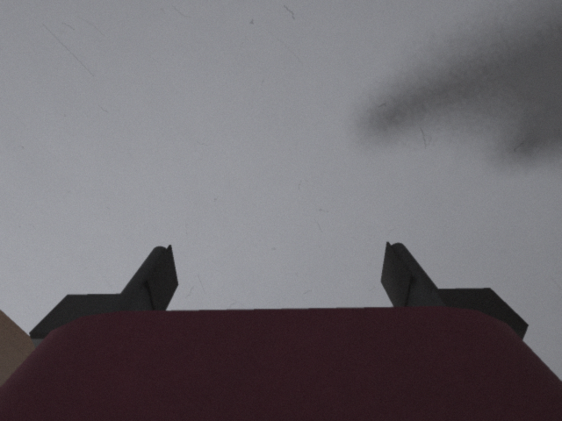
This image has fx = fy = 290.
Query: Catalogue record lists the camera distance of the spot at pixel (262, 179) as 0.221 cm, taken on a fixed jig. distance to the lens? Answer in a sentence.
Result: Roughly 0.221 m. The 0.221 cm figure must have the wrong number or unit.
